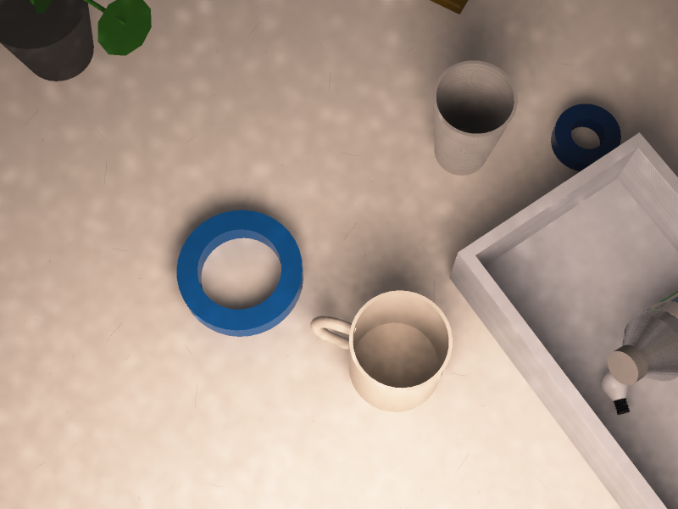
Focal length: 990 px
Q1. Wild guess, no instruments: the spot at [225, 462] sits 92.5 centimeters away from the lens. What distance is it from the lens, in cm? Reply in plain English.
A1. It's about 86.9 cm away.

